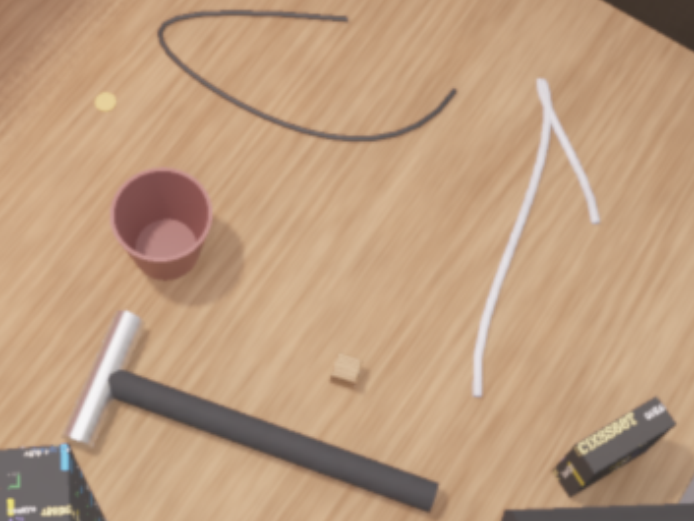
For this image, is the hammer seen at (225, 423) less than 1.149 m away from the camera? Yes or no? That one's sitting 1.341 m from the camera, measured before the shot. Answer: no
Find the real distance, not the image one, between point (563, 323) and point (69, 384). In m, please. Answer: Straight line: 0.517 m.
